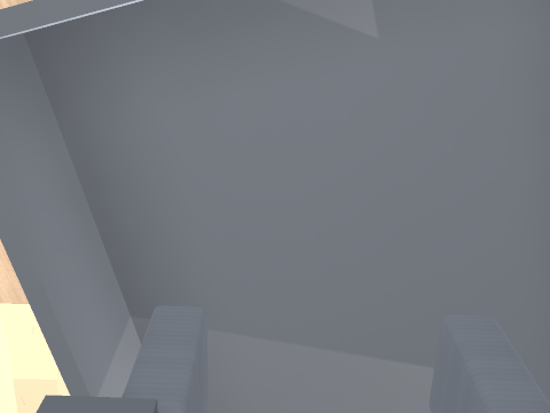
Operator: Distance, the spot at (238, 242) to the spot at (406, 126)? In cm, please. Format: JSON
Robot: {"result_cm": 7.4}
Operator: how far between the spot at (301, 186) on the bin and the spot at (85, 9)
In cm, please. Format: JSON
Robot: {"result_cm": 10.1}
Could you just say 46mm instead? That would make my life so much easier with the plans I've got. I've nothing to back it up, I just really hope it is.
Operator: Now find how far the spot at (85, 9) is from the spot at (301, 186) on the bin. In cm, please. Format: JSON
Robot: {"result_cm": 10.1}
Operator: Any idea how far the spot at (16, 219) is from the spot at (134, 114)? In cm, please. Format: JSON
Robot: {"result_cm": 6}
